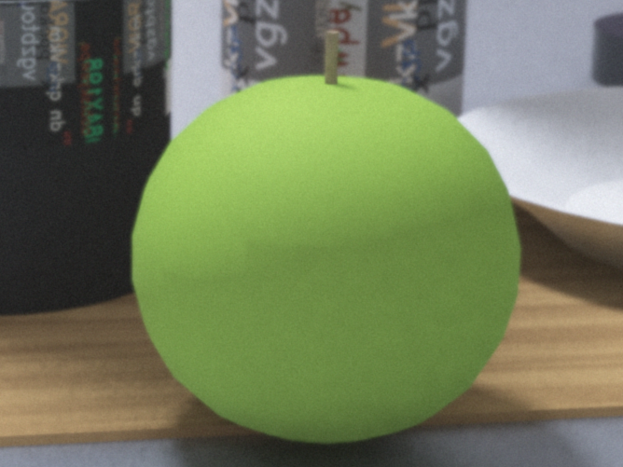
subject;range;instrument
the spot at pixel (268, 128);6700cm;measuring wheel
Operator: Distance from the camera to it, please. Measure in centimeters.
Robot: I think there's been a mix-up: it looks like 37.4cm, not 6700cm.
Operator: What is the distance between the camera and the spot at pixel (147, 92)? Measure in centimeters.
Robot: 47.4cm
